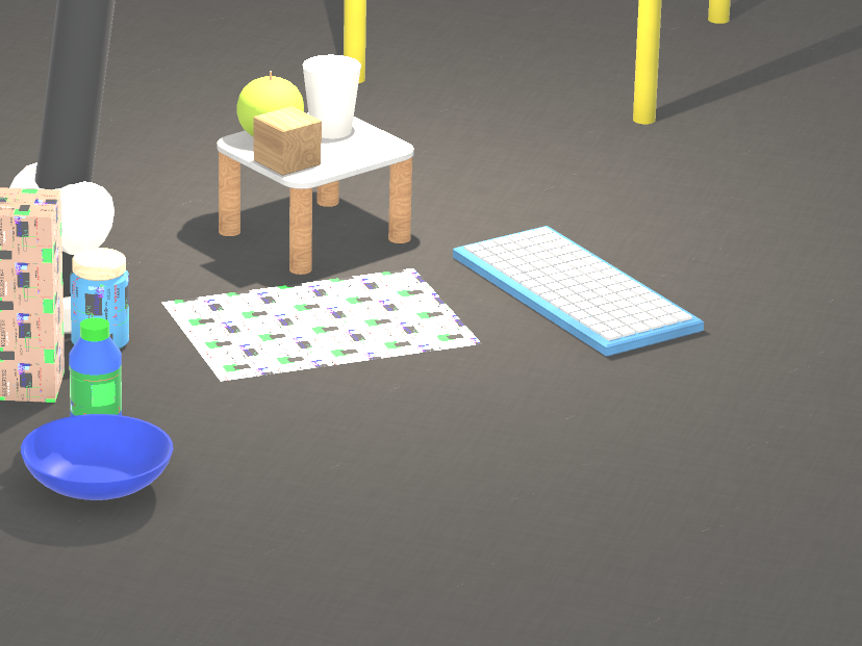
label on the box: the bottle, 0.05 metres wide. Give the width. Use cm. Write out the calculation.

Real size = 5.0 cm (your figure)
There's nothing to calculate: the width is 5.0 cm.
